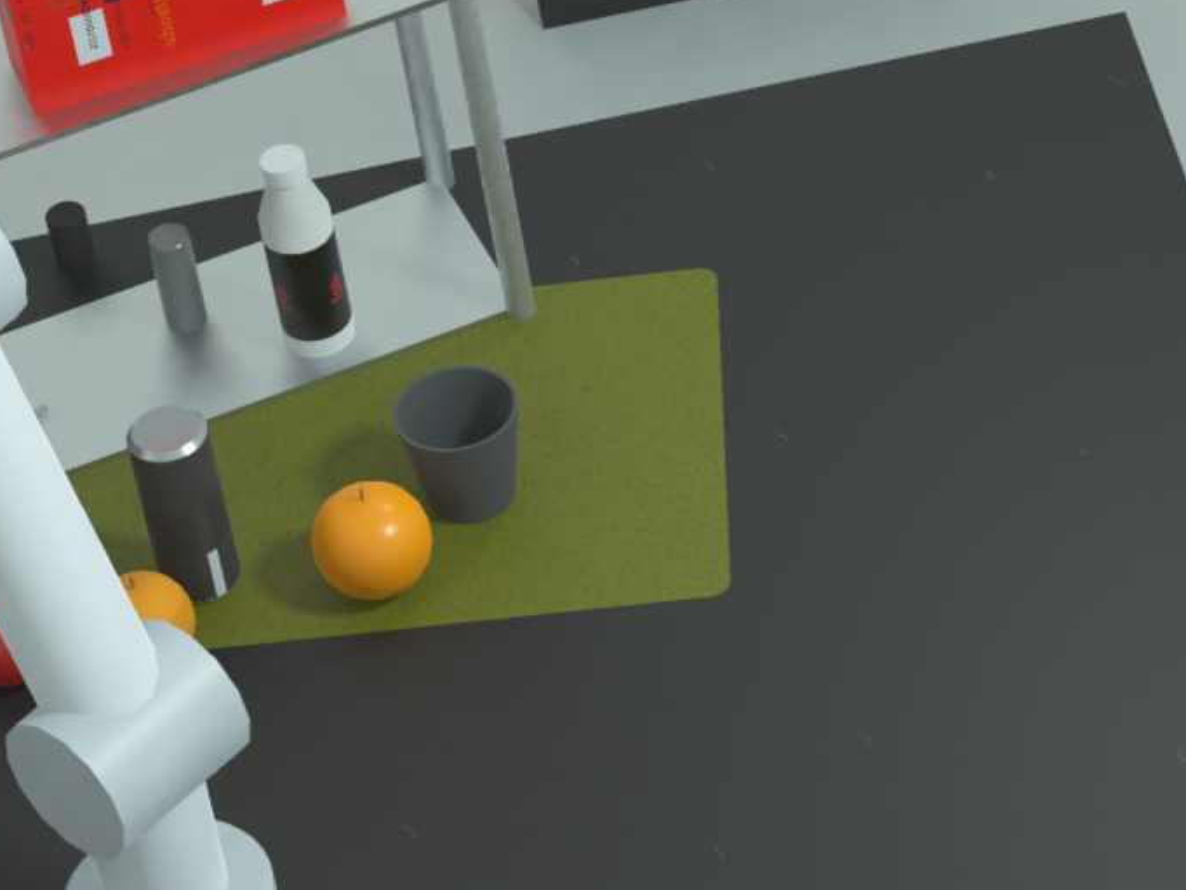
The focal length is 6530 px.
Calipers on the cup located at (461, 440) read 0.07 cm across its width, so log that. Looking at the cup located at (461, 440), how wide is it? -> I think there's been a mix-up: it looks like 0.07 m, not 0.07 cm.
